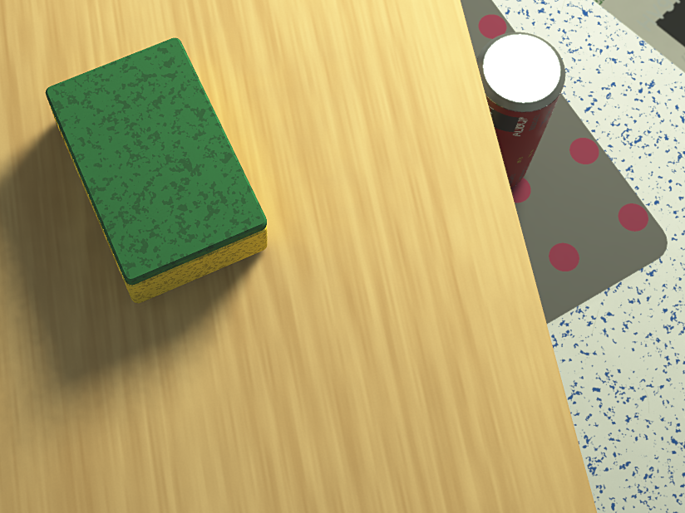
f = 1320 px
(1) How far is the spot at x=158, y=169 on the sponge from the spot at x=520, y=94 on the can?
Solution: 28.9 cm
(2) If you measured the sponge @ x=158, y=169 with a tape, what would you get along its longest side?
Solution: 10.3 cm
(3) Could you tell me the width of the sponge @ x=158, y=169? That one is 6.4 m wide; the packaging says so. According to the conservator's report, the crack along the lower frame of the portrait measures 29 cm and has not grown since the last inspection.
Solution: It looks closer to 6.4 cm, so I'd double-check that 6.4 m.
